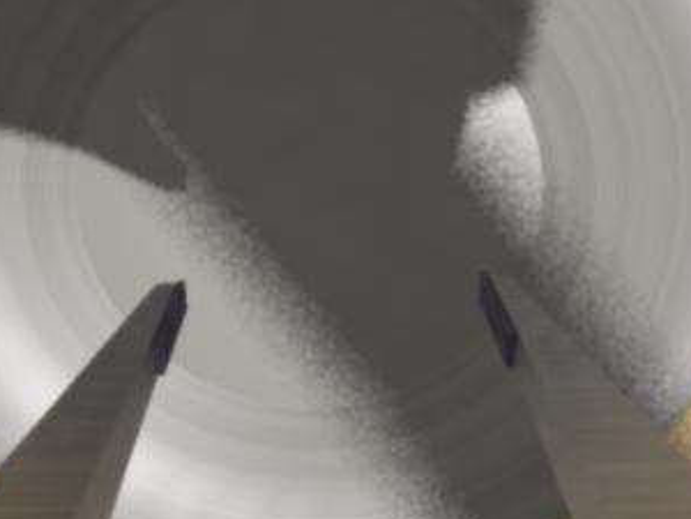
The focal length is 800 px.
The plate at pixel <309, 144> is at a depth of 16.2 cm.
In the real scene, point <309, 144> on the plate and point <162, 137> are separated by 3 cm, point to point.
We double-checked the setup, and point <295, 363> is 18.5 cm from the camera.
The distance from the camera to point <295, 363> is 18.5 cm.
